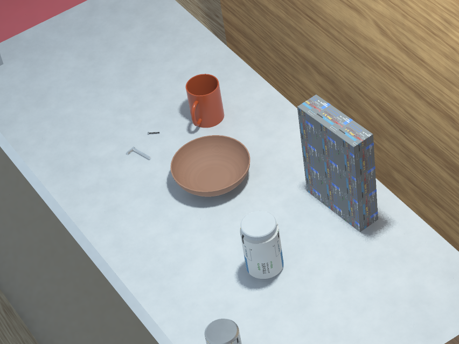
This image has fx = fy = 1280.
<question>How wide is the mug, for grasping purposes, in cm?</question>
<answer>I'd say 8 centimetres.</answer>
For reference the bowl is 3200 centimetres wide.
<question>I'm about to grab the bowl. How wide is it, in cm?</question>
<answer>It looks closer to 20 centimetres, so I'd double-check that 3200 centimetres.</answer>
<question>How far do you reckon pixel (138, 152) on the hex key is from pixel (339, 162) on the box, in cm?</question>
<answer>I get 61 centimetres.</answer>
